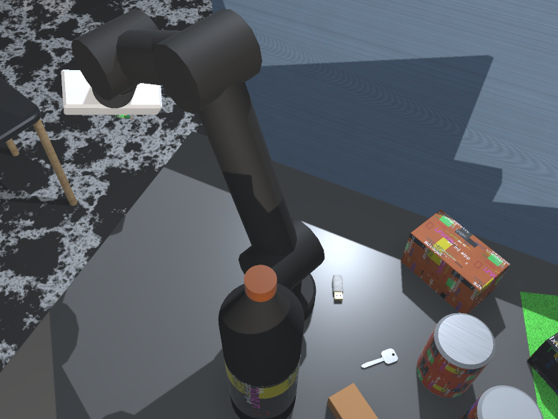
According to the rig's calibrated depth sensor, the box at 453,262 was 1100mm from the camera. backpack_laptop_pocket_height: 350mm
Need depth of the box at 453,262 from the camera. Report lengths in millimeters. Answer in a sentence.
Relative to the camera, the box at 453,262 sits at a depth of 1100mm.
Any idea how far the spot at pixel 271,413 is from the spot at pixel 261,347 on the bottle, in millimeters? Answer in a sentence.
A string stretched from the spot at pixel 261,347 on the bottle to the spot at pixel 271,413 would measure 258mm.
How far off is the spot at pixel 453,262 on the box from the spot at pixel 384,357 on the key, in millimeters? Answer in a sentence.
Going straight from the spot at pixel 384,357 on the key to the spot at pixel 453,262 on the box covers 226mm.
